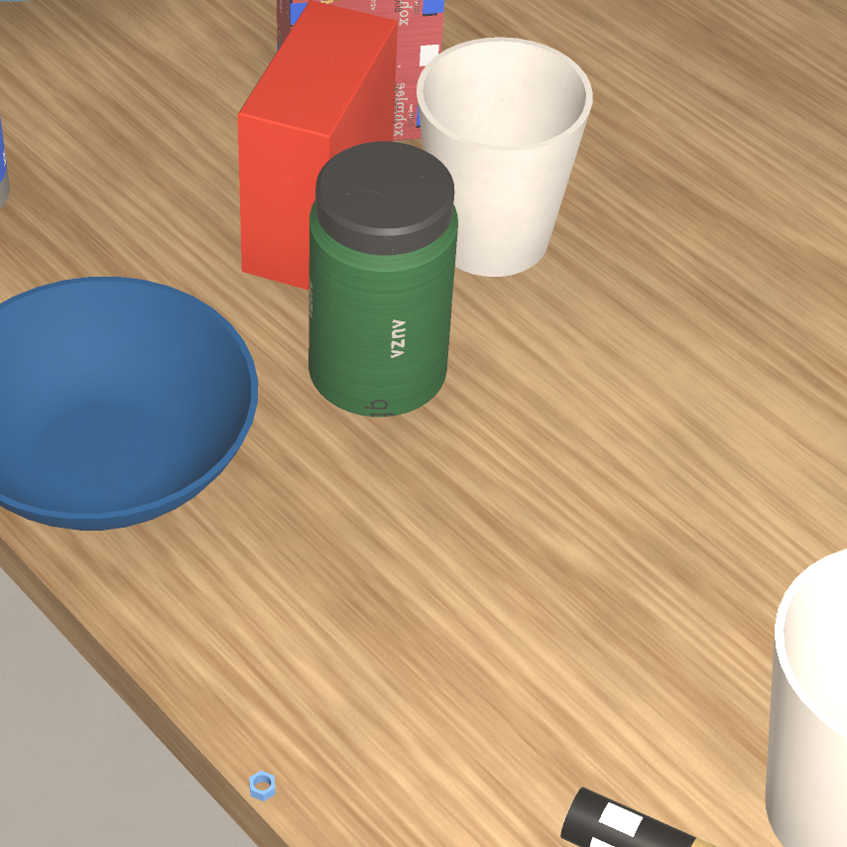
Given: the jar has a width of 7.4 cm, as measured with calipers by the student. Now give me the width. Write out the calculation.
Physical size ≈ 7.4 cm (from the question)
No estimate is needed, so the answer is 7.4 cm.
